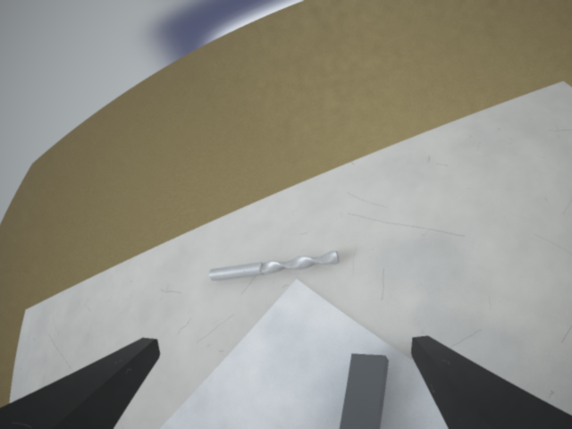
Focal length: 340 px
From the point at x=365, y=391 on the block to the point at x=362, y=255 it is 100mm.
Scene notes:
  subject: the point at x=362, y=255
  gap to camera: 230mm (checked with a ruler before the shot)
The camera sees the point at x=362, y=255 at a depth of 230mm.
